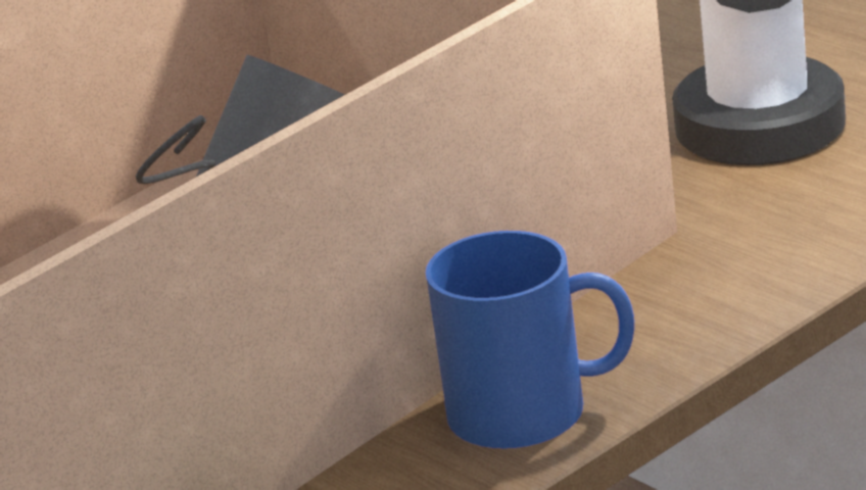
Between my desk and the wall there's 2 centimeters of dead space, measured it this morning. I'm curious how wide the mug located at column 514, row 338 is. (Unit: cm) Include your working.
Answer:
Depth ≈ 150.6 cm
Endpoints: (437, 349), (633, 320)
Size in the image = sqrt((633 - 437)^2 + (349 - 320)^2) = 198 px
Focal length ≈ 2490 px
Physical size = depth * size in the image / focal length = 150.6 * 198 / 2490 = 12.0 cm
